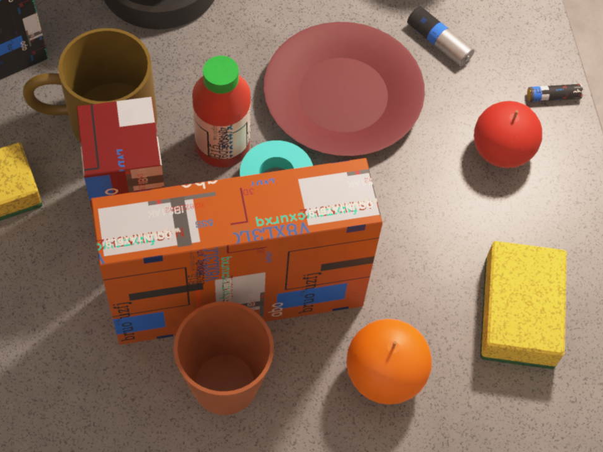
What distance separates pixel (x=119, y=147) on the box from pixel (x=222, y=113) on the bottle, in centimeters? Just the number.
10.6

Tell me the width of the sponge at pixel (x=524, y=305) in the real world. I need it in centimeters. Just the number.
6.7

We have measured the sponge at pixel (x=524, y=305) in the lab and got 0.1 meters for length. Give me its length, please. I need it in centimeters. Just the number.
10

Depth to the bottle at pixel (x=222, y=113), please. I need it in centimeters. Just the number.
97.1

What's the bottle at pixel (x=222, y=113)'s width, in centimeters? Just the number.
4.8

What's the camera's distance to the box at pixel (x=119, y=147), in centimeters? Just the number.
91.3

